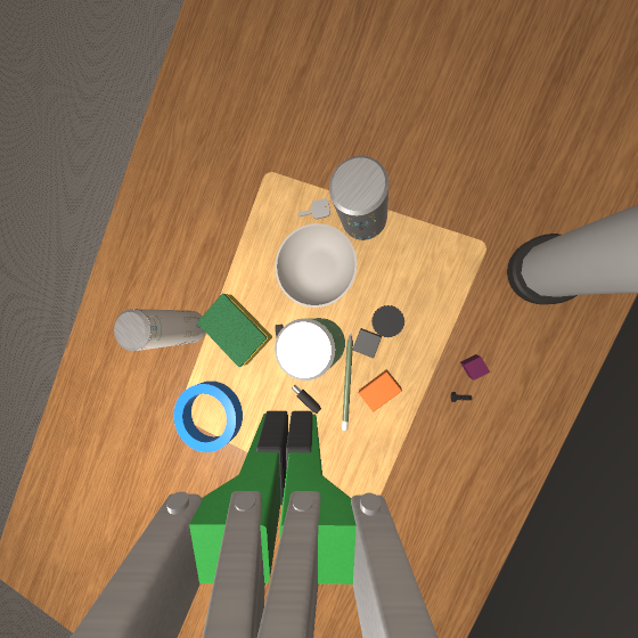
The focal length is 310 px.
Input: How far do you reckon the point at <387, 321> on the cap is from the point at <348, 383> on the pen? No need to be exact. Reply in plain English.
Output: My estimate is 4 inches.
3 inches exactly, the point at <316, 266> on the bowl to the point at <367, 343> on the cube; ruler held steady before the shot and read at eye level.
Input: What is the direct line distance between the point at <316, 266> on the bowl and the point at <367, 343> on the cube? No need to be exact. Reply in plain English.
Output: 3 inches, as you mentioned.
